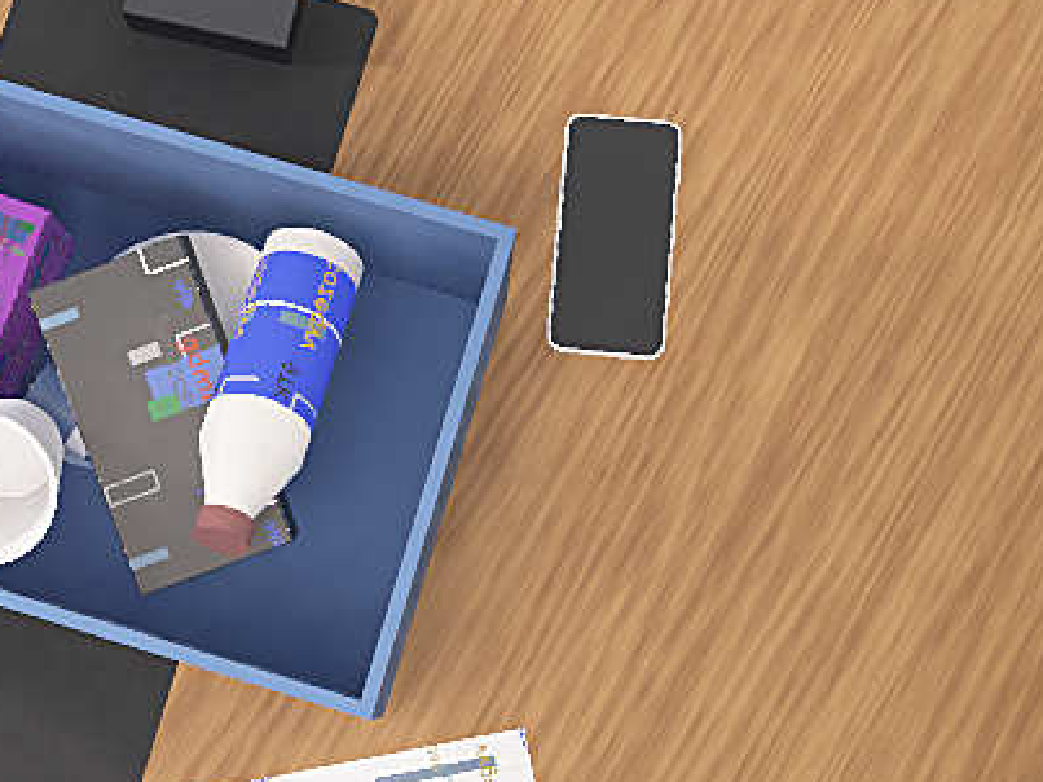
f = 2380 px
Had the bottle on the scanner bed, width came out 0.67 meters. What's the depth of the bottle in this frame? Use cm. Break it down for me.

0.67 meters can't be right, so I'll go by the picture.
True size ≈ 5.3 cm
Opposite edges: (221, 376), (319, 408)
Apparent size = √((319 - 221)² + (408 - 376)²) = 103 px
Depth = focal length · true size / apparent size = 2380 · 5.3 / 103 = 122.5 cm
